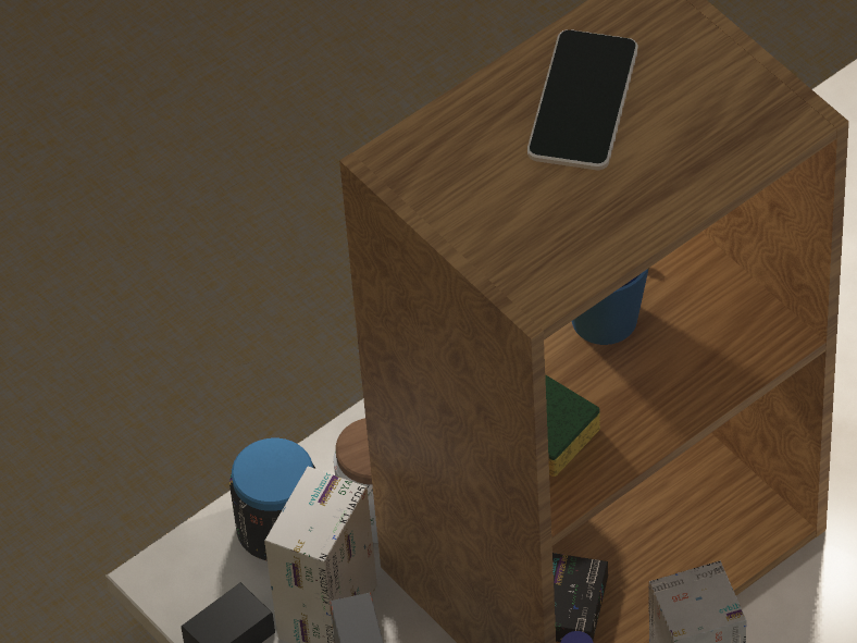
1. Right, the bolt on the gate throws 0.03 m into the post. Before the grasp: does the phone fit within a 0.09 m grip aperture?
Yes
